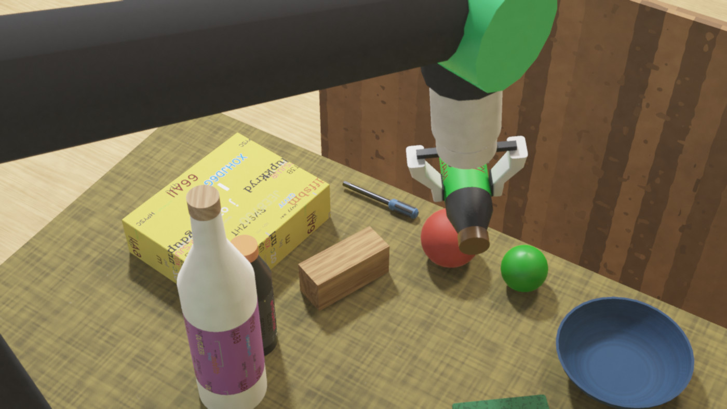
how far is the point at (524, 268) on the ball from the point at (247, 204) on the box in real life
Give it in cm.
34.4 cm.
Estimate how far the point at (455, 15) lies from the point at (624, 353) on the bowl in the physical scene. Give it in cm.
56.1 cm.
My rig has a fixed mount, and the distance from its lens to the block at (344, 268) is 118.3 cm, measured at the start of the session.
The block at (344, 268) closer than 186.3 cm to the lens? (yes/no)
Yes.
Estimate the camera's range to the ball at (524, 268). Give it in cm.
118.1 cm.
